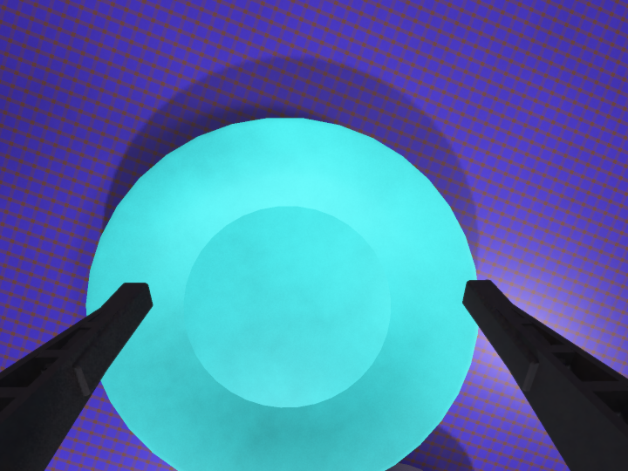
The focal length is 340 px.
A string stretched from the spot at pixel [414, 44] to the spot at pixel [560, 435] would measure 213 mm.
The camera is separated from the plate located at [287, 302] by 218 mm.
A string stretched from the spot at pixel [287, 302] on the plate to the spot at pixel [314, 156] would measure 94 mm.
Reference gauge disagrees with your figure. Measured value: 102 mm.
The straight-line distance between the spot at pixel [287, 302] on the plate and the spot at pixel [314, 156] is 102 mm.
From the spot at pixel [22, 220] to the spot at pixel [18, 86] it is 88 mm.
